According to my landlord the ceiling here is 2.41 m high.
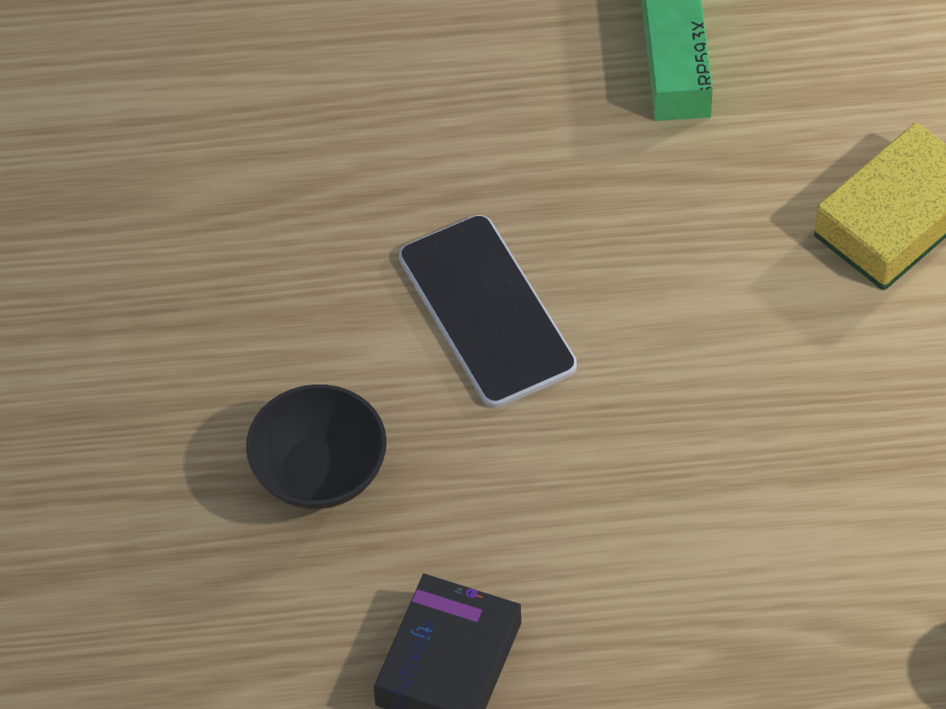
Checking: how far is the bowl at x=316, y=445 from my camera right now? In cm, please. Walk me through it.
Actual size ≈ 9.3 cm
Edge pixels: (270, 491), (362, 399)
Size in pixels = √((362 − 270)² + (491 − 399)²) = 130 px
Focal length ≈ 3660 px
Distance = focal length × actual size ÷ size in pixels = 3660 × 9.3 ÷ 130 = 261.8 cm
